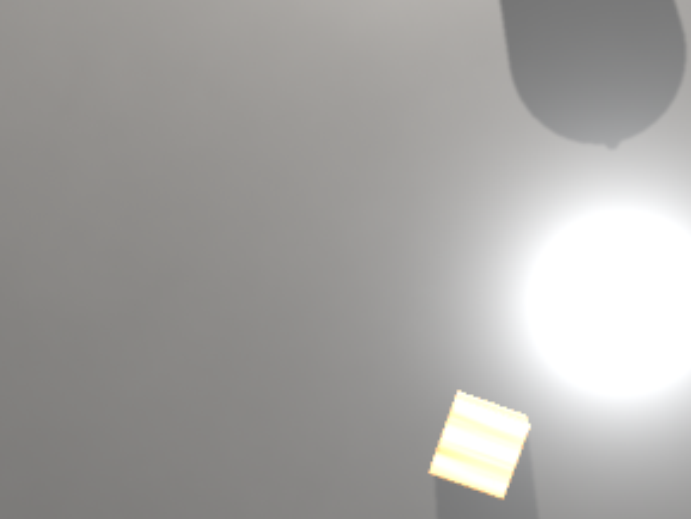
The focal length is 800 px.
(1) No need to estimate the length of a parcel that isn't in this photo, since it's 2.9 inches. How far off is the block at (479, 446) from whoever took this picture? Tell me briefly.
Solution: 14.1 inches.
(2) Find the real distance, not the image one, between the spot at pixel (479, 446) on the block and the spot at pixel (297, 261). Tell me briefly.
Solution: Roughly 5.2 inches.
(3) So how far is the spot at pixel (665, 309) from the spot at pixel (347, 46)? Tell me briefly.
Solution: Somewhere around 8.1 inches.
